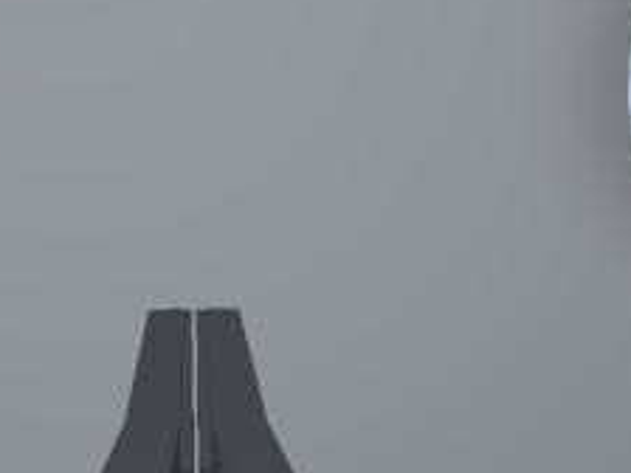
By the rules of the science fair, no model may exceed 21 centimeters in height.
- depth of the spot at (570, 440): 40.2 centimeters.
